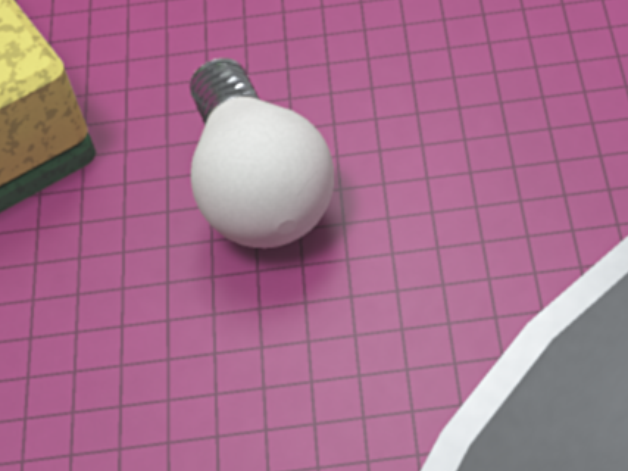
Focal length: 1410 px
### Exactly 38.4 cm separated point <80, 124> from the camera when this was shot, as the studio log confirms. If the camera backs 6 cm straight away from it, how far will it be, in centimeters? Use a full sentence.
Going by the figure you gave, it's 44.4 cm.

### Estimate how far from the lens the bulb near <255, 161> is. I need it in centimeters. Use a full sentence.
Measured from the camera, the bulb near <255, 161> is 34.5 cm away.

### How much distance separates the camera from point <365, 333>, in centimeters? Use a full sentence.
The depth at point <365, 333> is 35.2 cm.

